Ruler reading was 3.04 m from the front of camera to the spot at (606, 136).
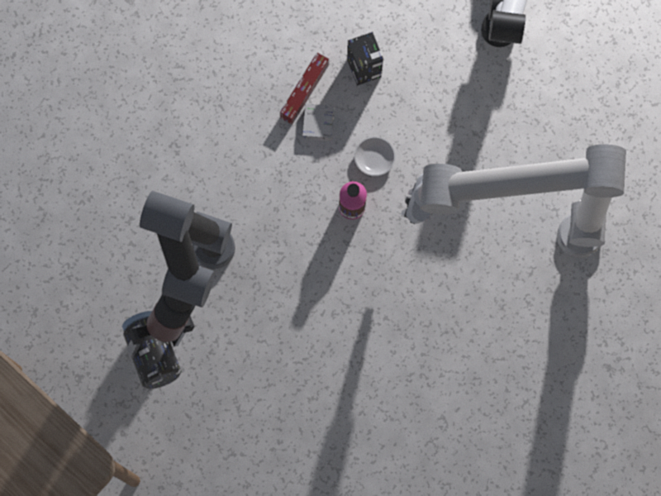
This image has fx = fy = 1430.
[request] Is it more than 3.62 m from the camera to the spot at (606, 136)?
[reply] no
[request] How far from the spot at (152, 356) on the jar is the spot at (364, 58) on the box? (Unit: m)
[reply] roughly 0.8 m
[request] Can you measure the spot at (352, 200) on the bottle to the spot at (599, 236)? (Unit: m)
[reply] roughly 0.5 m
